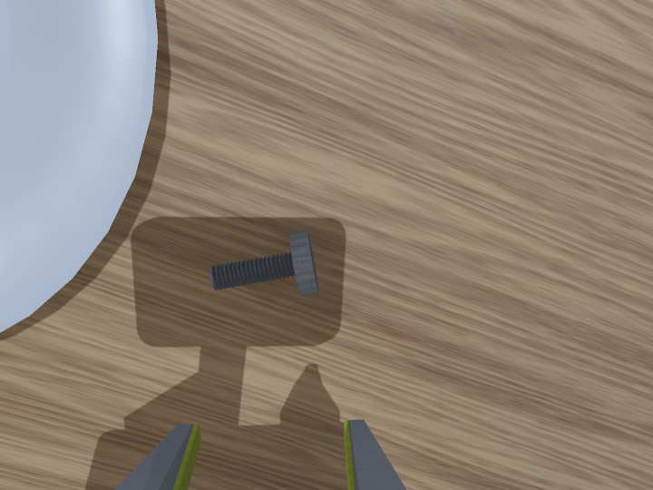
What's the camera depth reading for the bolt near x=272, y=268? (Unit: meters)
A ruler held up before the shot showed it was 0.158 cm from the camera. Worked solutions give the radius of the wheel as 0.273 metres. It looks closer to 0.158 metres, so I'd double-check that 0.158 cm.
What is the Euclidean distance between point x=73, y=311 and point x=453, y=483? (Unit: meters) 0.151 metres.
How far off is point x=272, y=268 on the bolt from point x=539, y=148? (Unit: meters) 0.089 metres.
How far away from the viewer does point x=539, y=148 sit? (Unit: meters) 0.163 metres.
